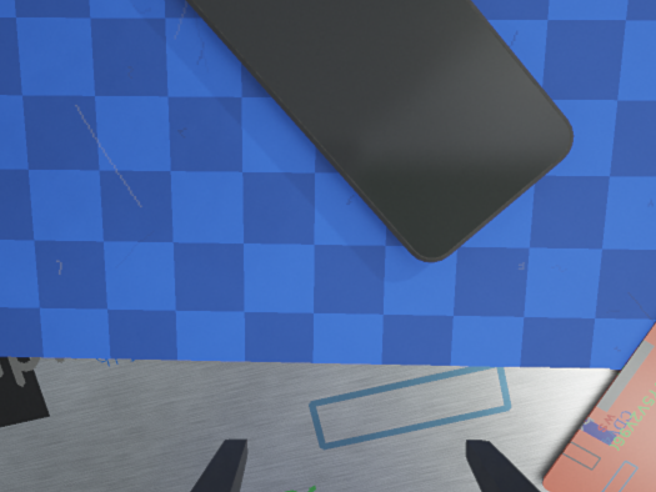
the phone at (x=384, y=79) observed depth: 6.7 inches
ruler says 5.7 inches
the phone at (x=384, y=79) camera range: 5.7 inches
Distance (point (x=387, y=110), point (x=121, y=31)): 3.2 inches
